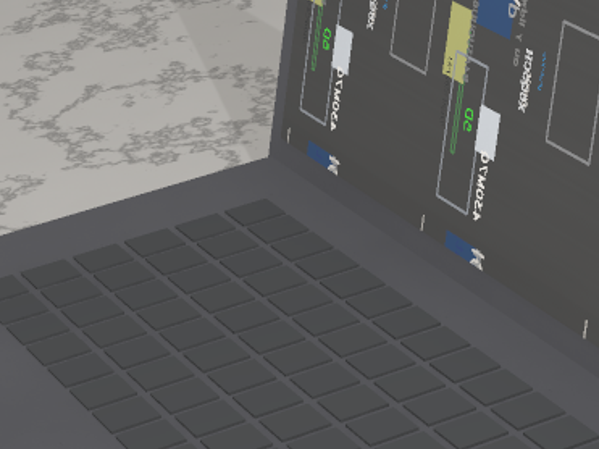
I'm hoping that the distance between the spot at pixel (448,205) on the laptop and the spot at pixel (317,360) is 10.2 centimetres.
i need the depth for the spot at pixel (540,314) 83.2 centimetres or so.
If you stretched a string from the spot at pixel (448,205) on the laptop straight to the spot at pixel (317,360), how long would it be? approx 7.8 centimetres
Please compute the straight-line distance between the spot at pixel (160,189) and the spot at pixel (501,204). That's roughly 17.3 centimetres.
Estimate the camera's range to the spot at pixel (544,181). 82.7 centimetres or so.
